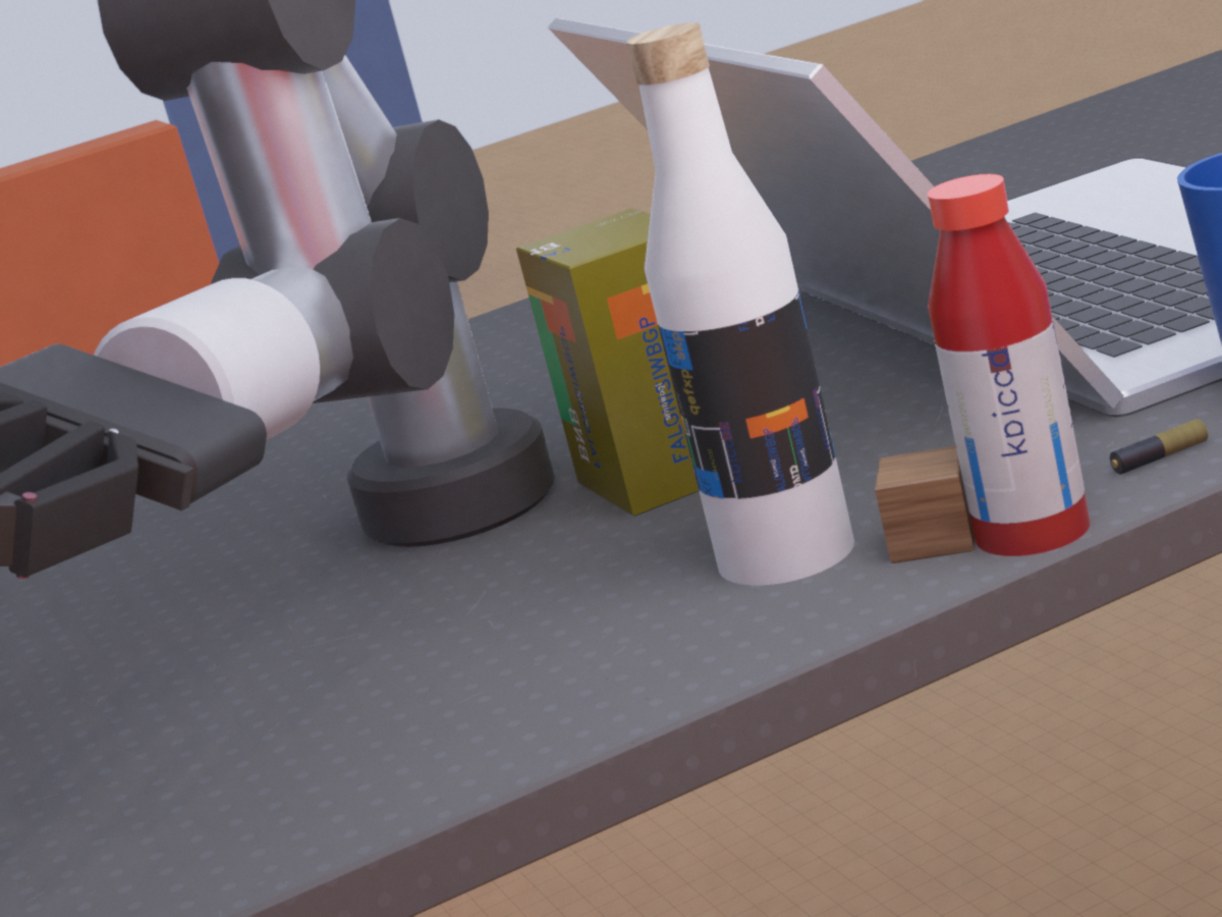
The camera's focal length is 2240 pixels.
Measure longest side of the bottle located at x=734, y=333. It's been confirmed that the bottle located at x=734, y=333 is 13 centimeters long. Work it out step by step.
Real size ≈ 13.0 cm (as stated)
No estimate is needed, so the answer is 13.0 cm.
